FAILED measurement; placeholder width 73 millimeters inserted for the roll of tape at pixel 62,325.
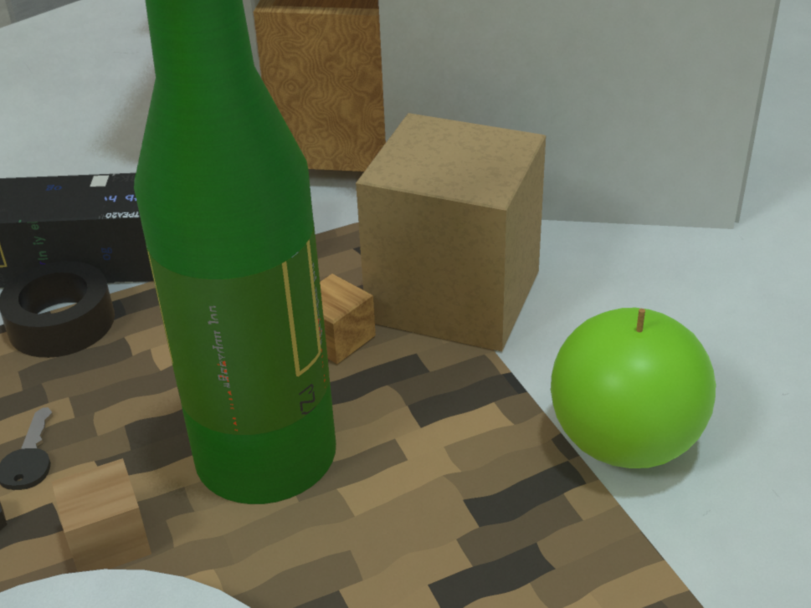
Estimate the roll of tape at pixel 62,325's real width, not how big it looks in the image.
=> 48 millimeters
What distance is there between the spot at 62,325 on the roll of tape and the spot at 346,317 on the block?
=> 132 millimeters
